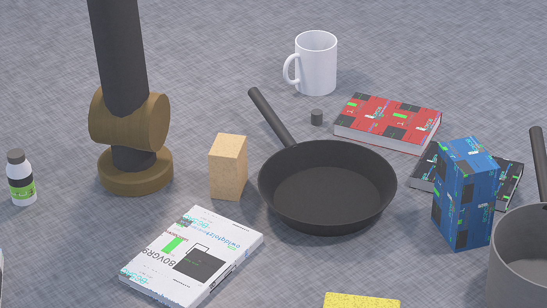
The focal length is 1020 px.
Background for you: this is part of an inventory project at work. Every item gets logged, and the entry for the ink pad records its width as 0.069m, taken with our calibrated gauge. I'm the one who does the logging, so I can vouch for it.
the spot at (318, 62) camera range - 1.99m
